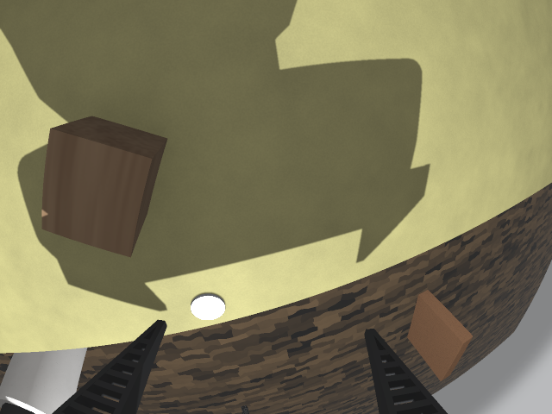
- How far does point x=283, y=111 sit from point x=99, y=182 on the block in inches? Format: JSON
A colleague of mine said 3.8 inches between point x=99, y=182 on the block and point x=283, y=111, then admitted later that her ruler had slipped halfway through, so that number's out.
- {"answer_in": 3.1}
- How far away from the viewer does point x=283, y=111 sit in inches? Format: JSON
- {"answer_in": 4.4}
